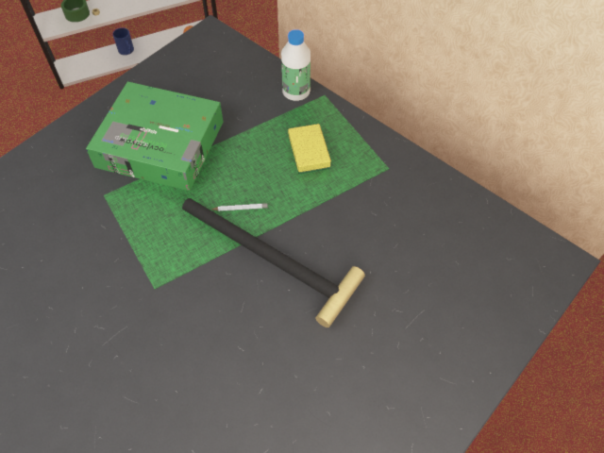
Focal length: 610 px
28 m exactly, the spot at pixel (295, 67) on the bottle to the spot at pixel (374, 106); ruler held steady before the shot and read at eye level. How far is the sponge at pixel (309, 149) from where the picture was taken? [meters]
1.152 m
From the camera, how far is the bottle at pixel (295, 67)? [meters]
1.18 m
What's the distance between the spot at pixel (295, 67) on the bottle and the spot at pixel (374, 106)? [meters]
28 m can't be right. It looks like about 0.46 m.
